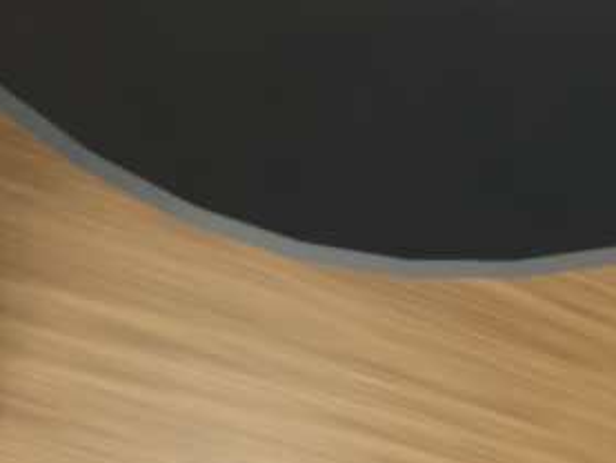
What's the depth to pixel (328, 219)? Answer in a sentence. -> The depth of pixel (328, 219) is 121 millimetres.
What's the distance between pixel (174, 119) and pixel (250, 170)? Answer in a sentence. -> Measured point to point, pixel (174, 119) and pixel (250, 170) are 13 millimetres apart.
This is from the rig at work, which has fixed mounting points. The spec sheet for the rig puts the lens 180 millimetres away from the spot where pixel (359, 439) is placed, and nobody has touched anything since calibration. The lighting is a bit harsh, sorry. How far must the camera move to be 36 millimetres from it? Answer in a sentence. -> It works out to 144 millimetres.
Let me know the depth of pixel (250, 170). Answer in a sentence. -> The distance from the camera to pixel (250, 170) is 120 millimetres.
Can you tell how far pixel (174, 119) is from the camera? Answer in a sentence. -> The depth of pixel (174, 119) is 118 millimetres.
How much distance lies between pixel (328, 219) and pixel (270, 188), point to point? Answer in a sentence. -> A string stretched from pixel (328, 219) to pixel (270, 188) would measure 10 millimetres.
